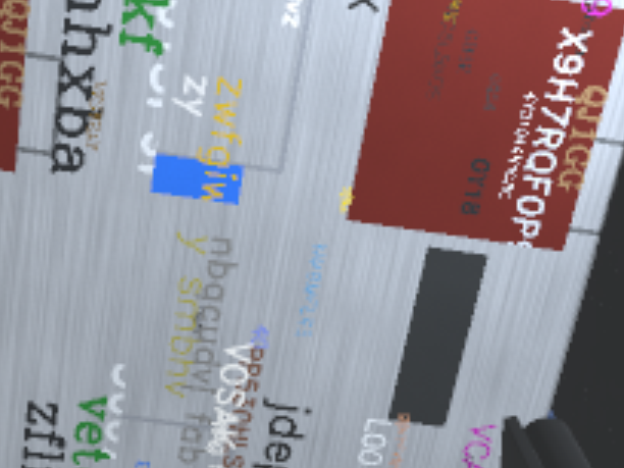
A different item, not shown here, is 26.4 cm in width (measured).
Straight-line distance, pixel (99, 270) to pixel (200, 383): 4.6 cm.
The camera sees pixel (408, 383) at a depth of 32 cm.
